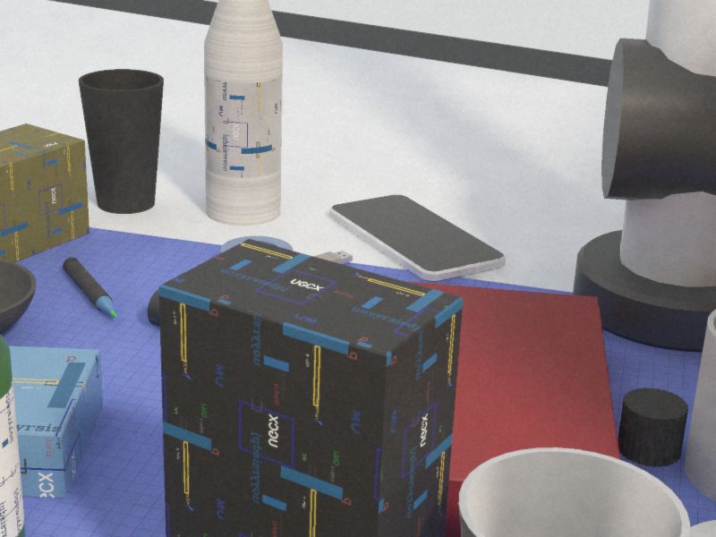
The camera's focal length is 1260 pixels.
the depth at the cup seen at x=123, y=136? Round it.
The depth is 0.97 meters.
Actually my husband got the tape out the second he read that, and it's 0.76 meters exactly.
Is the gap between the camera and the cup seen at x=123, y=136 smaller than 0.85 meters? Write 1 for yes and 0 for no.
1
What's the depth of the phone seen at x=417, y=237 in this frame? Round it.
0.75 meters from the camera.
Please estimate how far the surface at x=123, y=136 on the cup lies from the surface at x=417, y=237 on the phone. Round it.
It comes to 0.19 meters.
